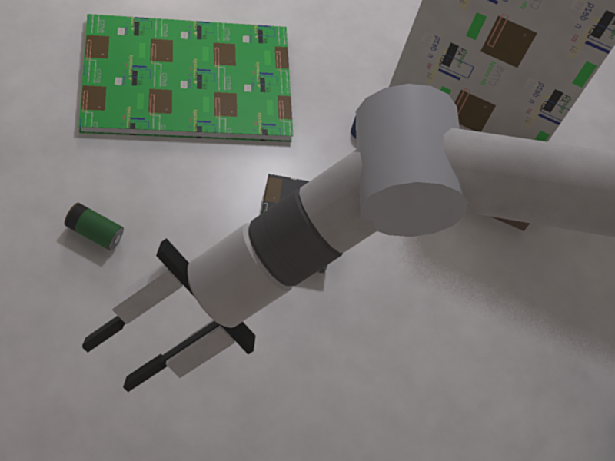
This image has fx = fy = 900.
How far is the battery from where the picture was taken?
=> 84.4 centimeters.
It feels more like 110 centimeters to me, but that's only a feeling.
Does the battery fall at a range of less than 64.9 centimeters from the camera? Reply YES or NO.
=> NO.
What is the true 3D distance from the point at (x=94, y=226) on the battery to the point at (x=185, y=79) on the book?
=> 20.8 centimeters.
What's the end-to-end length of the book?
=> 22 centimeters.
